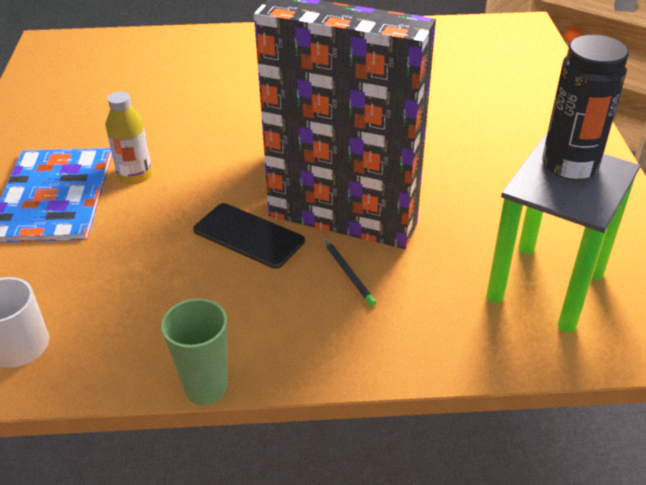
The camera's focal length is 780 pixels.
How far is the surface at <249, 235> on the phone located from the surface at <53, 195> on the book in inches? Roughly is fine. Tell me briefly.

Close to 12 in.

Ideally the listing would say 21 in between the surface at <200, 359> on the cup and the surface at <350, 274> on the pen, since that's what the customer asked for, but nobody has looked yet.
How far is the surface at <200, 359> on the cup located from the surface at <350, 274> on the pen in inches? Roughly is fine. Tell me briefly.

Roughly 11 in in a straight line.

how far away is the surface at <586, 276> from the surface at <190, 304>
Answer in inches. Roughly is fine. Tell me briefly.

roughly 17 in

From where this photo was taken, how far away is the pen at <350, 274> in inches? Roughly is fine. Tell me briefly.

Depth: 39 in.

